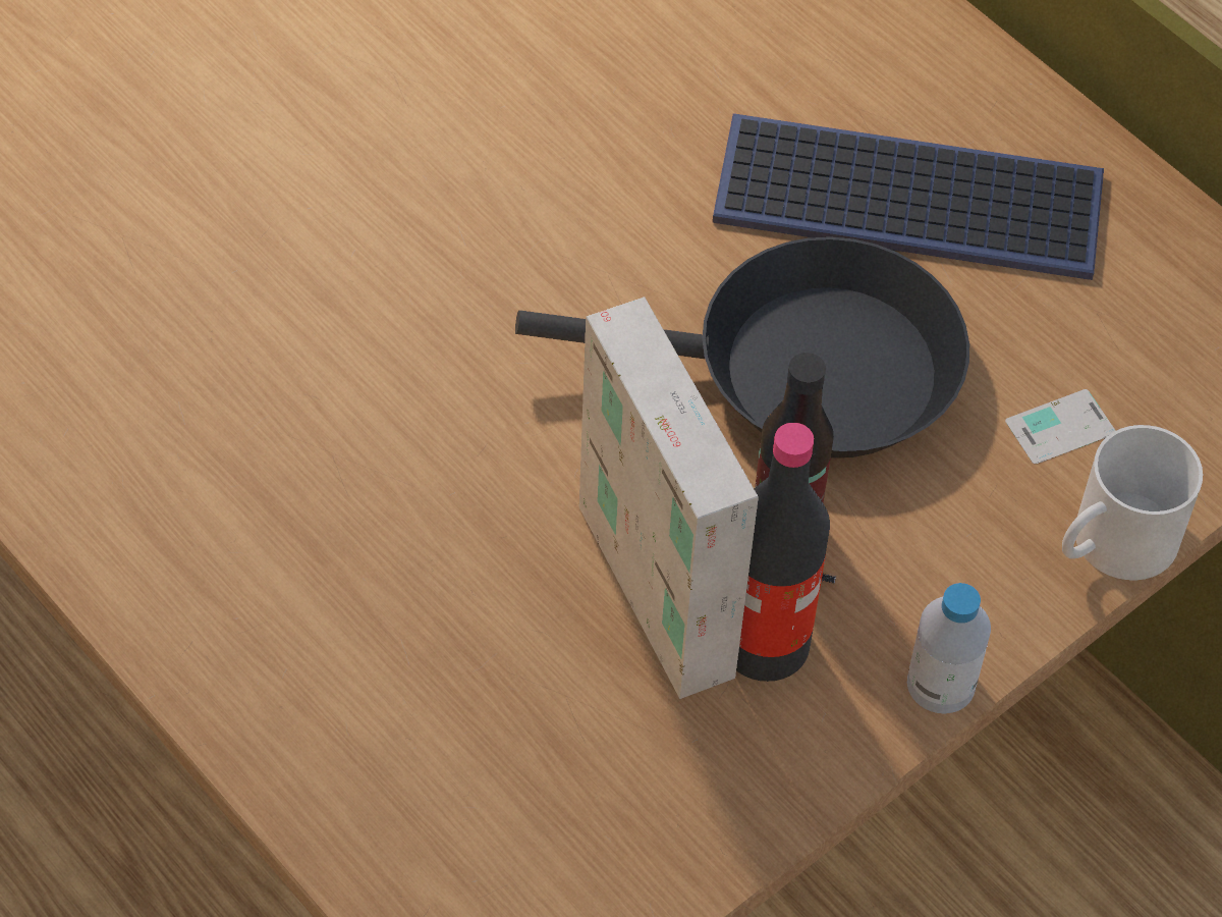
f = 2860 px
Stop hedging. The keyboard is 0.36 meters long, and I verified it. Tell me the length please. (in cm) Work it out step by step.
Actual size = 36.0 cm (from the question)
There's nothing to calculate: the length is 36.0 cm.
